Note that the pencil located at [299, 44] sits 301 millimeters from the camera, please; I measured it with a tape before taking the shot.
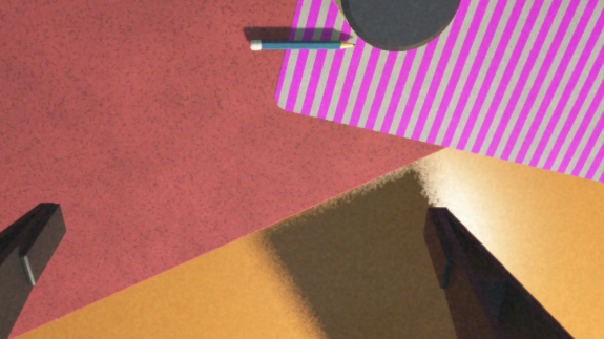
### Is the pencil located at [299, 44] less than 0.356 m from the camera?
yes

